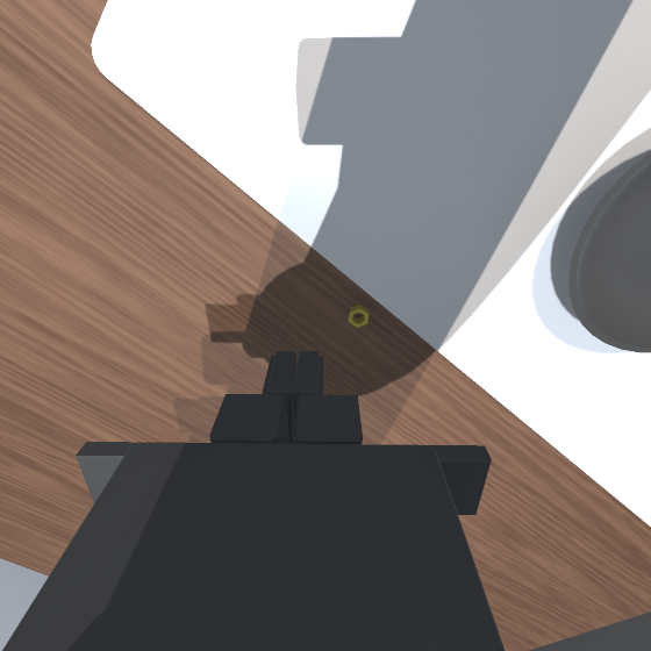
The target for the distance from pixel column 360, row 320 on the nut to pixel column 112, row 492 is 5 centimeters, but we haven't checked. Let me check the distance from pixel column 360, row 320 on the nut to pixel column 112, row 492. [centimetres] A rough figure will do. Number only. 13
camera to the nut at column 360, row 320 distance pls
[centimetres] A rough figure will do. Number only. 19
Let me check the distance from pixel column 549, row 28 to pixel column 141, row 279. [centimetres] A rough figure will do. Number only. 20
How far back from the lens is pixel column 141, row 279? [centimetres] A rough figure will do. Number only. 19
